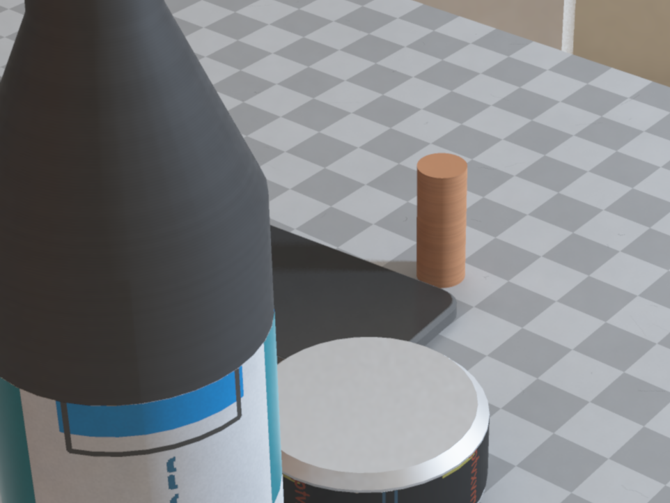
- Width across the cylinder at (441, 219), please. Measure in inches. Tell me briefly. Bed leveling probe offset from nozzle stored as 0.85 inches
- 0.8 inches or so.
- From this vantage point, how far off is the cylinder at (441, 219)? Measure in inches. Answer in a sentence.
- I'd say 29.1 inches.
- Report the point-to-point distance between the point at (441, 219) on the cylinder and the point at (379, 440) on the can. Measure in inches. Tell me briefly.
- Roughly 5.7 inches.
